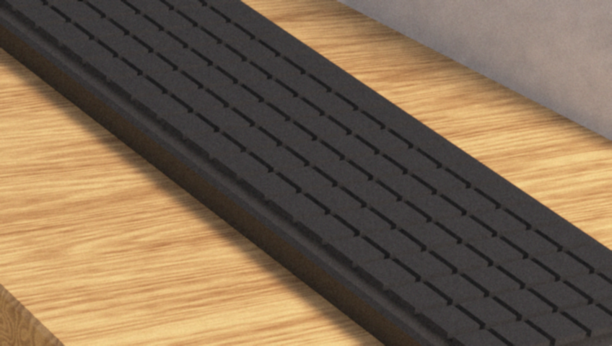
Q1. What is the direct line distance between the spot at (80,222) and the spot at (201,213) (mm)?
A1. 54 mm

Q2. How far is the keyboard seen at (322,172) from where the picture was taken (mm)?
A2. 1072 mm

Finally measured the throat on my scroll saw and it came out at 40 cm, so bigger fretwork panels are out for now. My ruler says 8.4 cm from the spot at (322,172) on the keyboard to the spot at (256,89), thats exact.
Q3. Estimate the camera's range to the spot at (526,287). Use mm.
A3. 1111 mm

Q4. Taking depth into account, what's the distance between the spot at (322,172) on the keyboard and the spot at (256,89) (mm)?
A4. 84 mm

